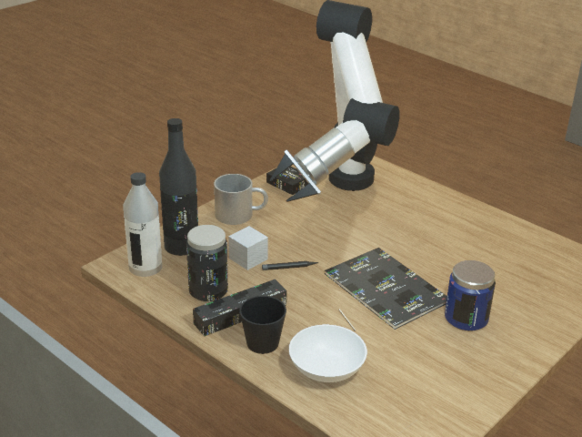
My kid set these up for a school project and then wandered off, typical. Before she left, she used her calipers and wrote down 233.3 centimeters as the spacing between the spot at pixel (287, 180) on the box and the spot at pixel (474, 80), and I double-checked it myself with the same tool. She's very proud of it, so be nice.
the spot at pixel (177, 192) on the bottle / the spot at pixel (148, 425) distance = 72.4 centimeters.
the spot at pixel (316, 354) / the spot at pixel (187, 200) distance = 43.8 centimeters.
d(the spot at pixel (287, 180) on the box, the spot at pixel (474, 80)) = 233.3 centimeters.
